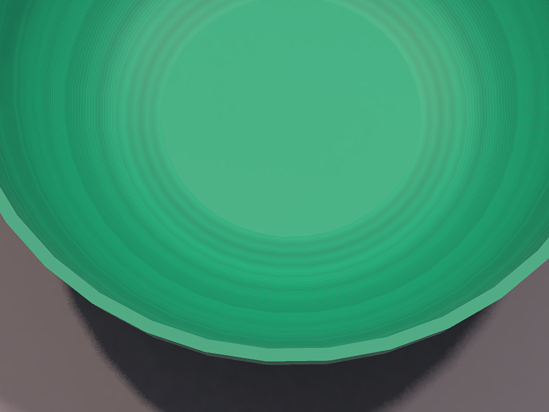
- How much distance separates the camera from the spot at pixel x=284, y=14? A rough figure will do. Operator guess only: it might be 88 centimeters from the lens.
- Roughly 76 centimeters.
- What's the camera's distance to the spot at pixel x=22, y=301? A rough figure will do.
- Roughly 73 centimeters.
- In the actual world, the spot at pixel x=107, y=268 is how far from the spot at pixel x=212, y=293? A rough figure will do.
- Roughly 3 centimeters.
